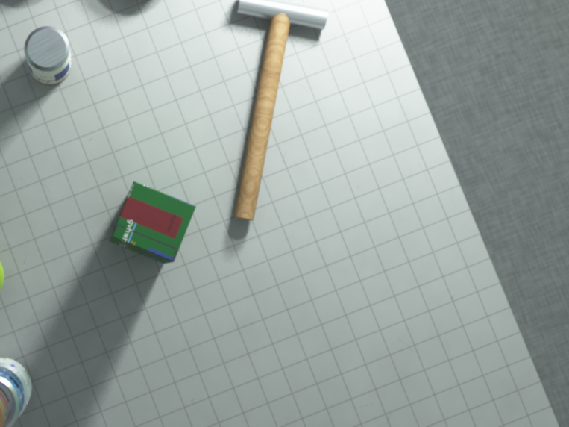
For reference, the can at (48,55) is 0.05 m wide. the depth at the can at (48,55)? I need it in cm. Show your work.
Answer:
Real span = 5.0 cm, as given
Edge pixels: (26, 57), (69, 53)
Apparent span = √((69 - 26)² + (57 - 53)²) = 43 px
Focal length ≈ 1460 px
Depth = focal length × real span / apparent span = 1460 × 5.0 / 43 = 169.8 cm
